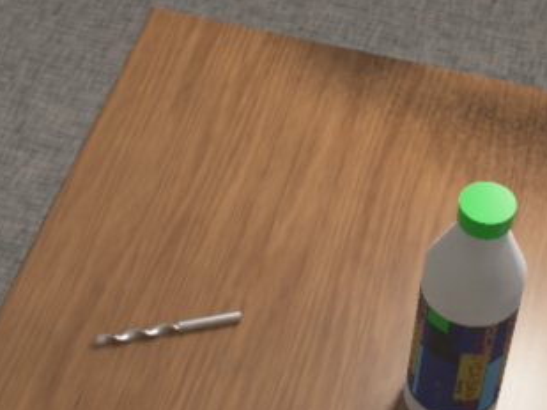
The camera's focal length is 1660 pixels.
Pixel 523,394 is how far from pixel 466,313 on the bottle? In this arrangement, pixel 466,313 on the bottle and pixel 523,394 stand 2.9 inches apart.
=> 2.9 inches
